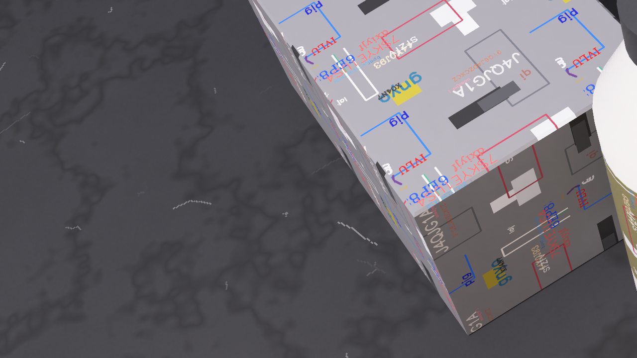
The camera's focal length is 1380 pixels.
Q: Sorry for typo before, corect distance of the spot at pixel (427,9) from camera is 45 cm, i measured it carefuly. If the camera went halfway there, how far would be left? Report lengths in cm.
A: 22.5
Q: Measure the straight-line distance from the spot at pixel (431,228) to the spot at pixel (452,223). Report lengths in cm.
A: 0.8
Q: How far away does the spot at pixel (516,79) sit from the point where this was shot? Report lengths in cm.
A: 42.1
